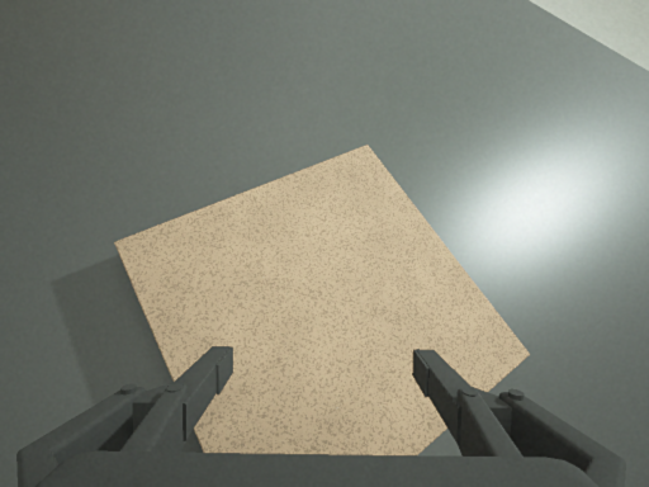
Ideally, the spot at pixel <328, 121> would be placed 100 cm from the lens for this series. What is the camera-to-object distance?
roughly 35.2 cm
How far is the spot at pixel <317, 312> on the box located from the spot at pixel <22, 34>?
roughly 40.2 cm
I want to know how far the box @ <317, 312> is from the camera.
roughly 23.3 cm
